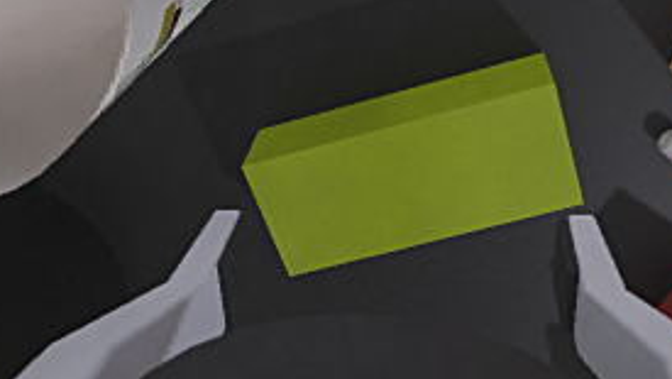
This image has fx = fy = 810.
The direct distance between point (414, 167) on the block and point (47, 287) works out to 12 cm.
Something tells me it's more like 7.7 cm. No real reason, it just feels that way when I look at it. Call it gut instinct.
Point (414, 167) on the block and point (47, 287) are 12 cm apart.
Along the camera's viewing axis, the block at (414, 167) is 24.4 cm out.
